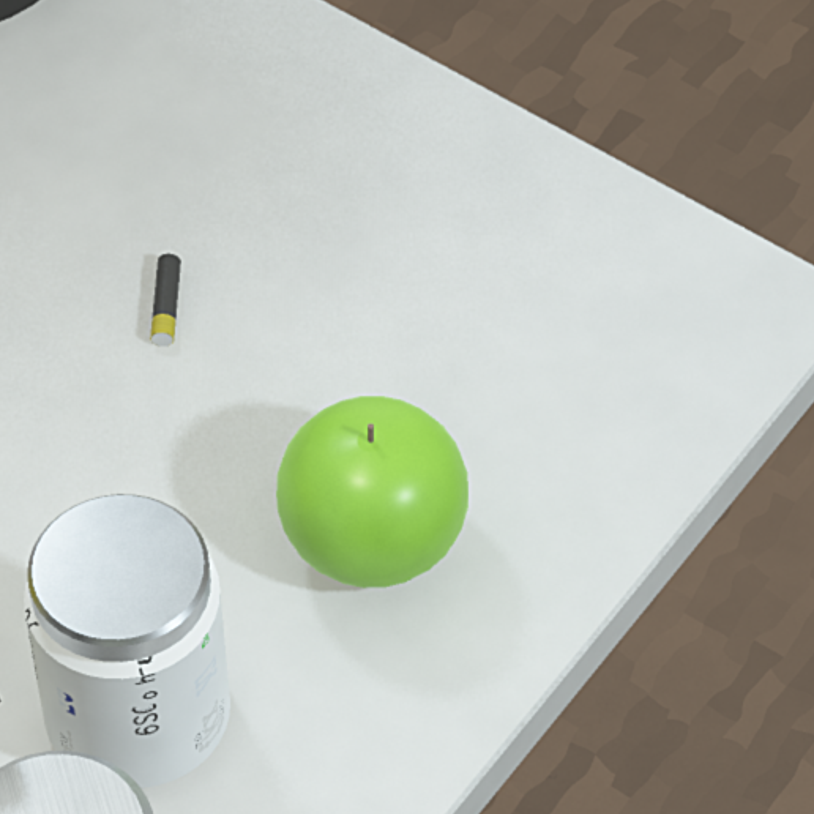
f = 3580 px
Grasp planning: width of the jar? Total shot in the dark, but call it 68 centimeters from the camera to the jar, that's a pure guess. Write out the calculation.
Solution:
Depth ≈ 137.2 cm
Edges: (31, 653), (222, 629)
Size in the image = √((222 - 31)² + (653 - 629)²) = 193 px
True size = depth · size in the image / focal length = 137.2 · 193 / 3580 = 7.4 cm
